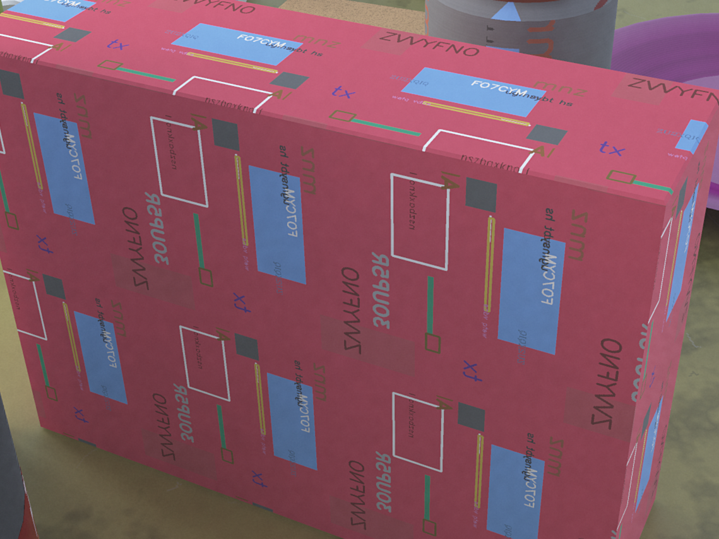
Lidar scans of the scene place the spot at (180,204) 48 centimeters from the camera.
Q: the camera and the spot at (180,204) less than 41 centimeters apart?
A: no
